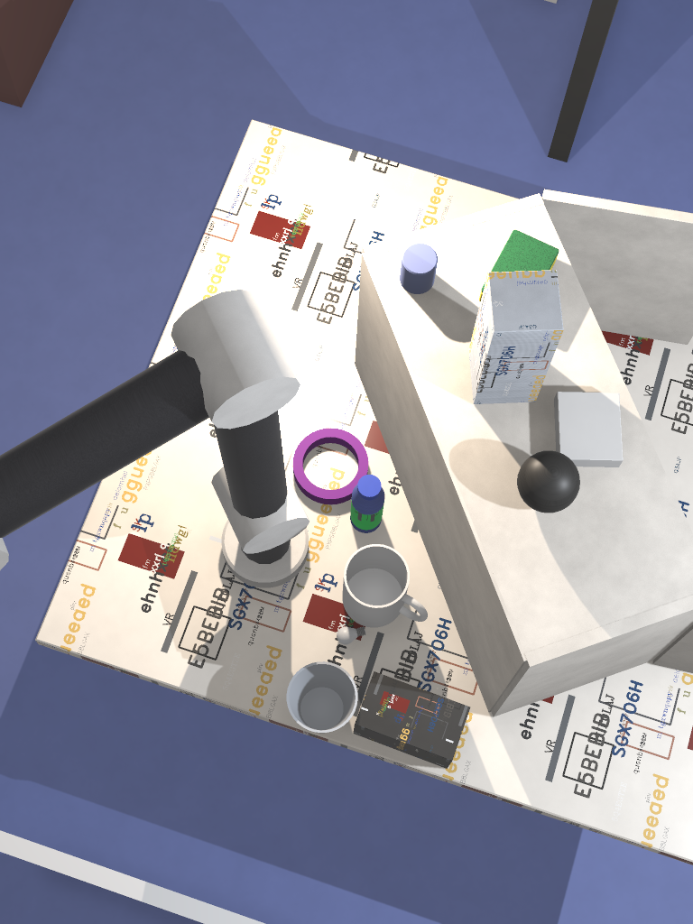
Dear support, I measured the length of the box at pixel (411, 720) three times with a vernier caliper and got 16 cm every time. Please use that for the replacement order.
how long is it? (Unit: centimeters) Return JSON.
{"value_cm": 16}
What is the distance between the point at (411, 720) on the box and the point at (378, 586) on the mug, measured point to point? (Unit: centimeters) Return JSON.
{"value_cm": 26}
